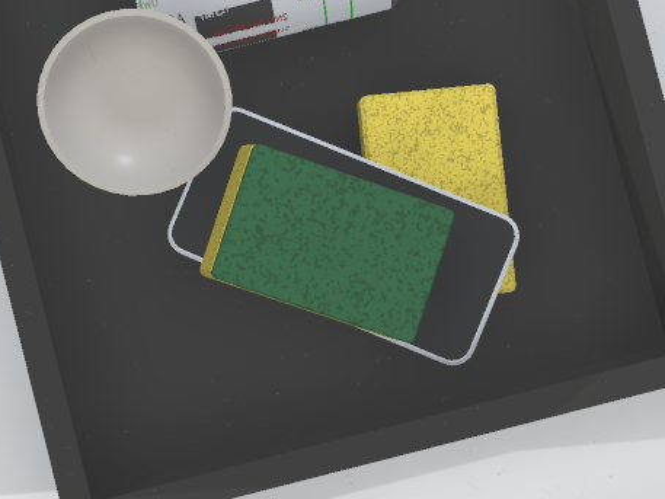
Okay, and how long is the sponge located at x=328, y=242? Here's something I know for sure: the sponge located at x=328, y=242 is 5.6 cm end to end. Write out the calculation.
Actual size: about 5.6 cm (from the question)
Answer: 5.6 cm
